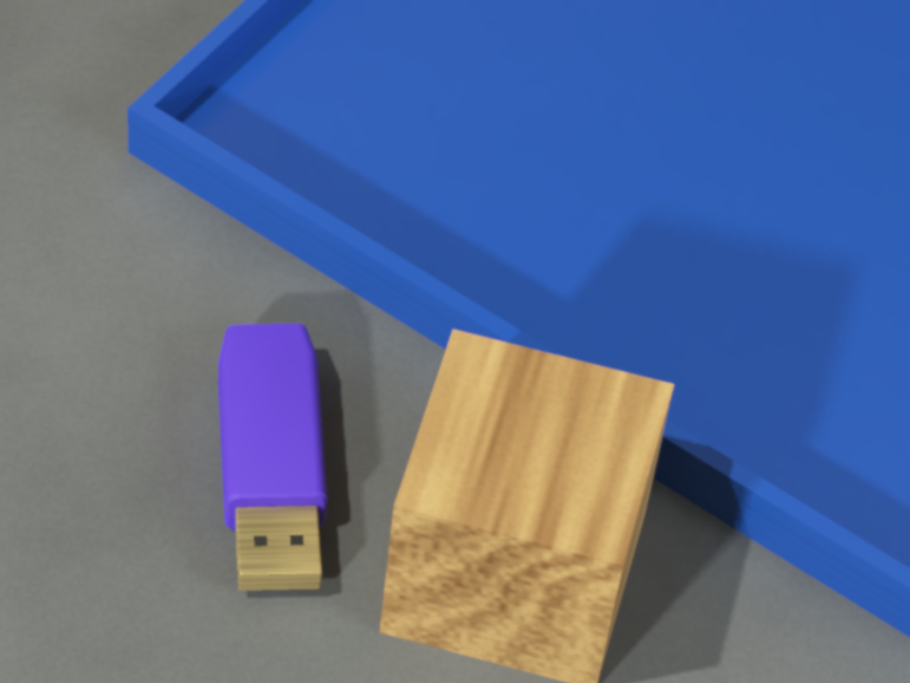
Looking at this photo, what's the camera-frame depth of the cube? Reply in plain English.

The camera sees the cube at a depth of 44.5 cm.

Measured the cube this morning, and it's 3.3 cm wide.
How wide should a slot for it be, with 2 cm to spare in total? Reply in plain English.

That comes to 5.3 cm.

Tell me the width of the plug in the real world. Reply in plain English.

The width across the plug works out to 1.5 cm.

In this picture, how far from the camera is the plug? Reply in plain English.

Along the camera's viewing axis, the plug is 47.7 cm out.

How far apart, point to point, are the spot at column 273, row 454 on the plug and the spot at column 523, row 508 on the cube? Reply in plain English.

The spot at column 273, row 454 on the plug and the spot at column 523, row 508 on the cube are 4.8 cm apart.

